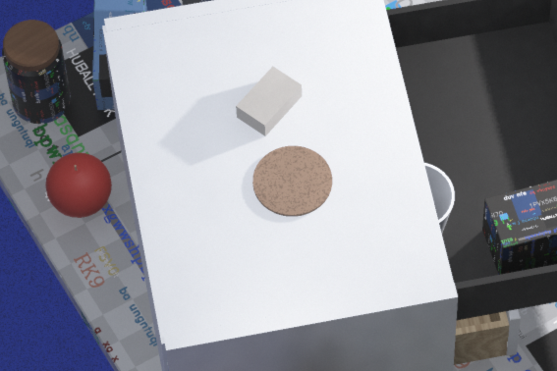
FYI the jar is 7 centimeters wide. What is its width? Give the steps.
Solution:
Physical span ≈ 7.0 cm (as stated)
So the width is 7.0 cm.
